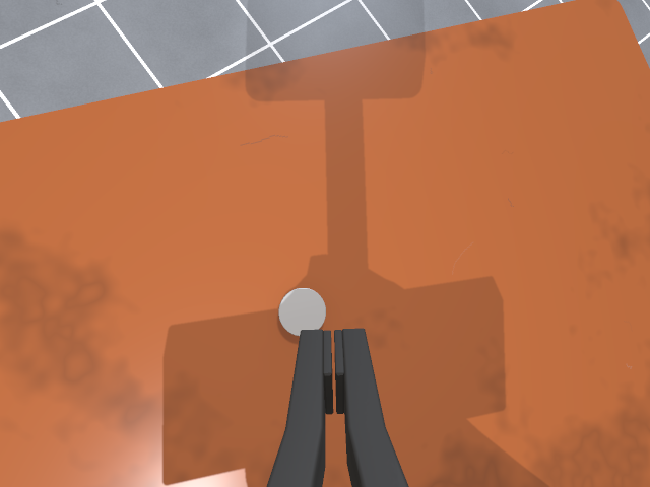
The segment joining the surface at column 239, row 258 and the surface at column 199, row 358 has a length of 4.2 centimetres.
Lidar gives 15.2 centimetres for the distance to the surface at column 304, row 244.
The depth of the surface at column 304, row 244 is 15.2 centimetres.
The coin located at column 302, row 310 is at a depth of 14.6 centimetres.
